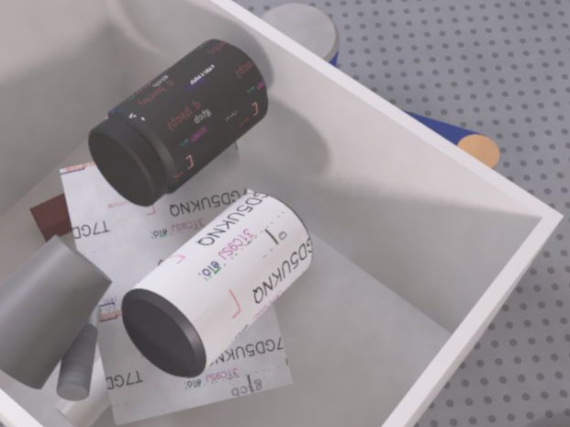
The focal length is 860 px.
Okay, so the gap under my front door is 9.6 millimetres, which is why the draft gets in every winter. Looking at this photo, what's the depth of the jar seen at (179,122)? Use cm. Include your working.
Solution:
True size: about 6.5 cm
Endpoints: (148, 82), (211, 161)
Apparent size = sqrt((211 - 148)^2 + (161 - 82)^2) = 101 px
Distance from the camera = focal length * true size / apparent size = 860 * 6.5 / 101 = 55.3 cm
